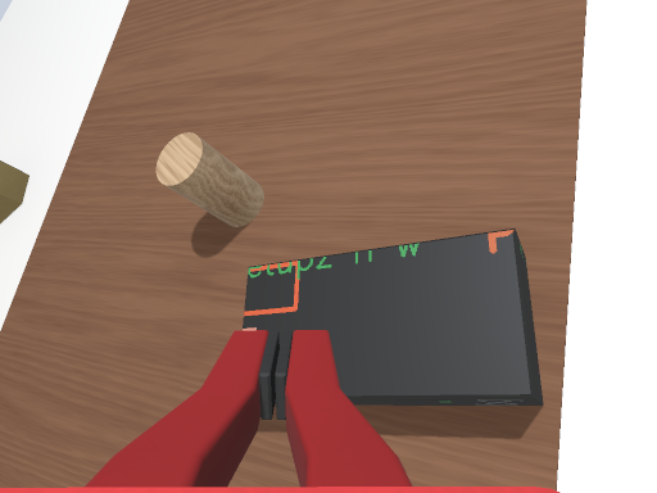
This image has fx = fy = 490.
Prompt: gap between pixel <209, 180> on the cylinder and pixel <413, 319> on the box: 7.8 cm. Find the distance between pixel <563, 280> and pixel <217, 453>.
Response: About 9.8 cm

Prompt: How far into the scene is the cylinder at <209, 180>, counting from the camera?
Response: About 15.2 cm

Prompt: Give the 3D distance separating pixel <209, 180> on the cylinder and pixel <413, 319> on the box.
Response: 7.8 cm

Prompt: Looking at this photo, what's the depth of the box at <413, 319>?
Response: About 11.3 cm

